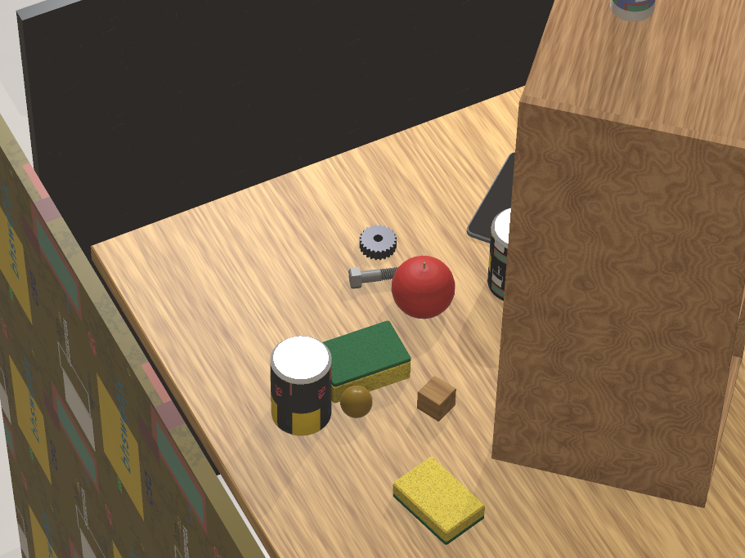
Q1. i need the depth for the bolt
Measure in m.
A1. ~3.58 m

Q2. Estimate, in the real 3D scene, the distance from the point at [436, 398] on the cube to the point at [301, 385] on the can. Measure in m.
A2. ~0.18 m

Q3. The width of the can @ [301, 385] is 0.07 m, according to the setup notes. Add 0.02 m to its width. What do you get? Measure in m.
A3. 0.09 m

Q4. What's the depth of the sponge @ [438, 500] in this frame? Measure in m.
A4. ~3.22 m

